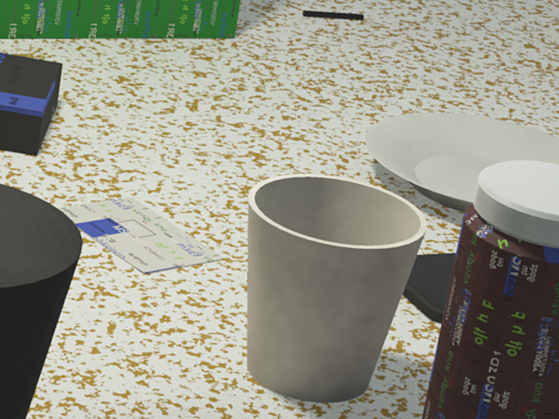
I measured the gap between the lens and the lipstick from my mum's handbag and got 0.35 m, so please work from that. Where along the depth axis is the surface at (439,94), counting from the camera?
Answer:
1.605 m.
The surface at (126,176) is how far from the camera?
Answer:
1.386 m.
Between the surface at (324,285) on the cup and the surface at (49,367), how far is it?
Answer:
0.138 m.
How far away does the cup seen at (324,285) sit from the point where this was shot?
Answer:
1.126 m.
